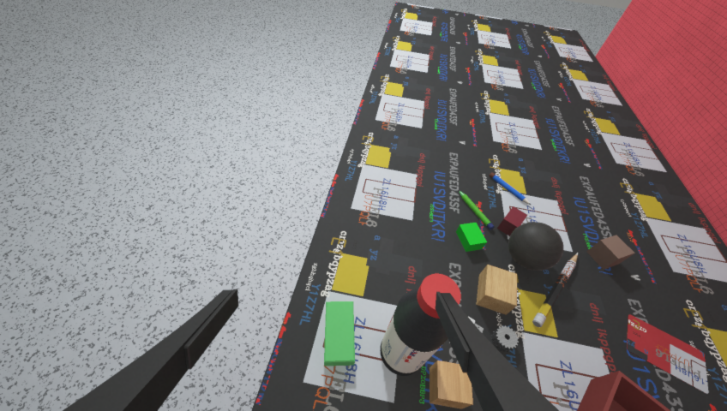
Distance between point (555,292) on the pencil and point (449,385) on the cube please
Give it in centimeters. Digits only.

20.7

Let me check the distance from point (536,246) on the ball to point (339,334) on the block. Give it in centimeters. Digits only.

27

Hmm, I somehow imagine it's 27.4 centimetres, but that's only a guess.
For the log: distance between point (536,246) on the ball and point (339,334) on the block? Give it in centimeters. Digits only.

27

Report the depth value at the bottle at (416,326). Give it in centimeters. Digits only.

24.5

